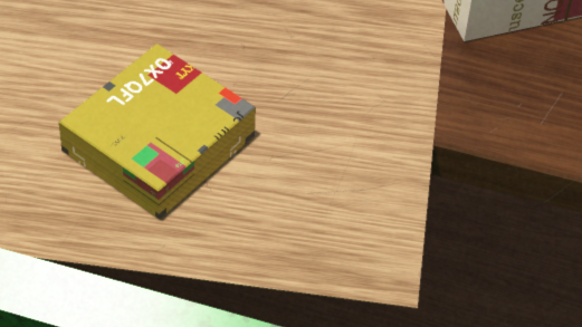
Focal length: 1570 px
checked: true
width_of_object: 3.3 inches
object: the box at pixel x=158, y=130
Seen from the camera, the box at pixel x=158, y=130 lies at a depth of 33.7 inches.
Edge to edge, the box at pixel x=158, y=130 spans 3.3 inches.
